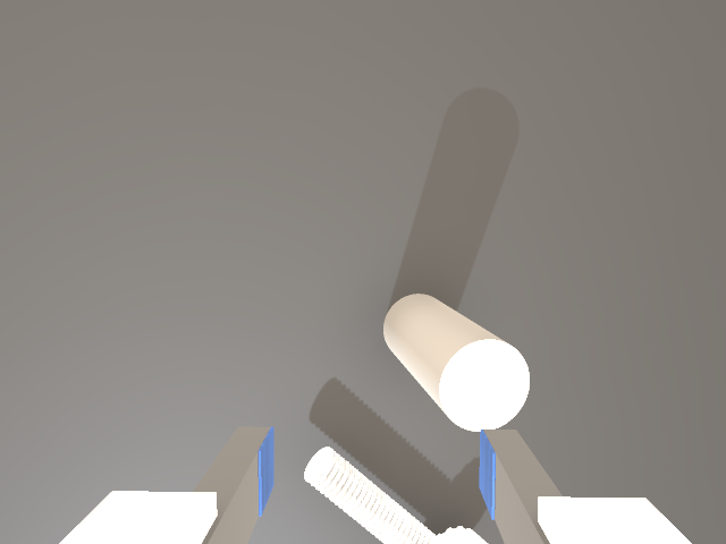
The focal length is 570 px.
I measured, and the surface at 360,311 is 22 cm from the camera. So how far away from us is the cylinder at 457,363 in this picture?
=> That's 15.9 cm.
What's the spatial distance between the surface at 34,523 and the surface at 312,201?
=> 15.5 cm
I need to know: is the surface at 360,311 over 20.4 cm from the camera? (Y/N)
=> Y
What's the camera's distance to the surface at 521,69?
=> The camera is 21.8 cm from the surface at 521,69.
